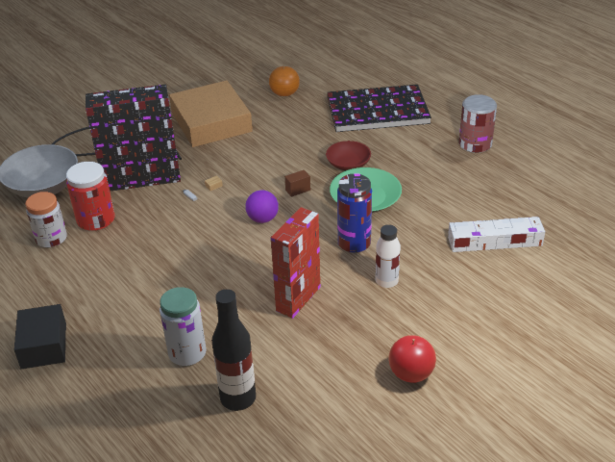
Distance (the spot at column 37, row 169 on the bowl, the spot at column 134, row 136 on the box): 27 cm
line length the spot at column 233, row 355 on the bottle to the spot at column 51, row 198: 59 cm
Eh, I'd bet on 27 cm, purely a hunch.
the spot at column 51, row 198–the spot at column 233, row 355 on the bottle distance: 59 cm
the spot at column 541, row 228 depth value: 171 cm
